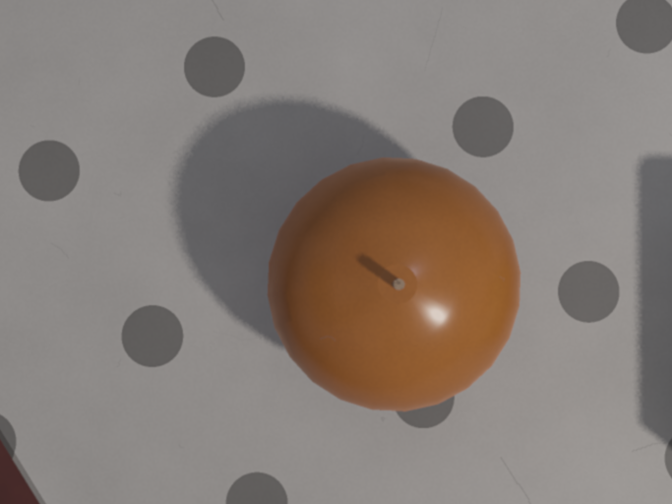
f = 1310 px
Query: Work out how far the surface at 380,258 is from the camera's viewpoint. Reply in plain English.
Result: The surface at 380,258 has a depth from the camera of 11.9 inches.
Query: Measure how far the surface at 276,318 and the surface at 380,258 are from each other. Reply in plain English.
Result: A string stretched from the surface at 276,318 to the surface at 380,258 would measure 1.4 inches.
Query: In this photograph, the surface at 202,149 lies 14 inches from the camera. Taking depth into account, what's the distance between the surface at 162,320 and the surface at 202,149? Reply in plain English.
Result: The 3D distance between the surface at 162,320 and the surface at 202,149 comes to 1.9 inches.
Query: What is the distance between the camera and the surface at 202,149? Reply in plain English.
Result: The z-distance from the camera to the surface at 202,149 is 14 inches.
